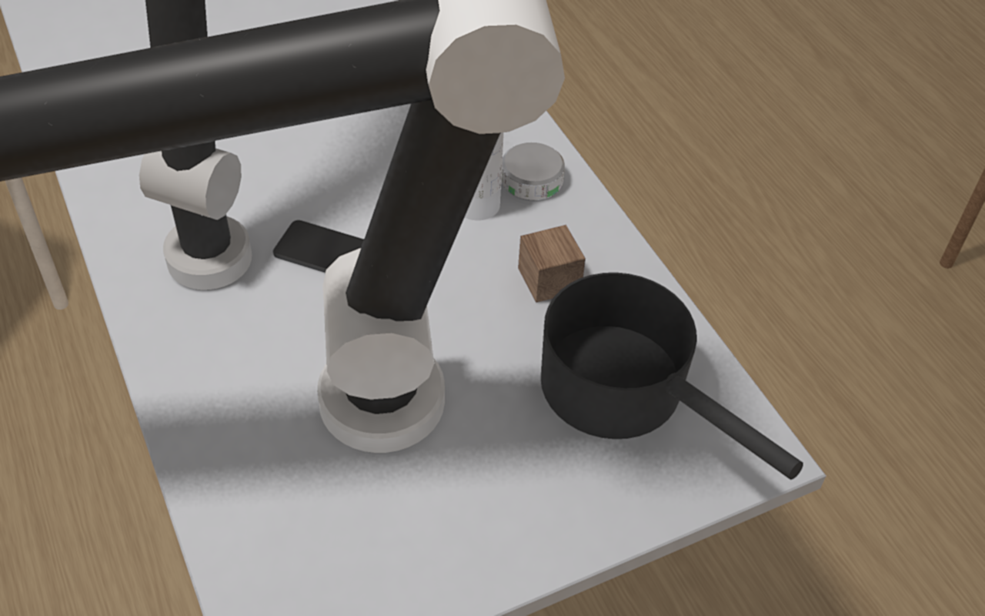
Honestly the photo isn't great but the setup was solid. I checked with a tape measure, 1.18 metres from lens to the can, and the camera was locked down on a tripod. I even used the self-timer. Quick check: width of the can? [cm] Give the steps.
Depth = 118.0 cm, as given
Edge pixels: (501, 169), (563, 172)
Size in the image = sqrt((563 - 501)**2 + (172 - 169)**2) = 62 px
Focal length ~ 1150 px
Physical size = depth * size in the image / focal length = 118.0 * 62 / 1150 = 6.4 cm
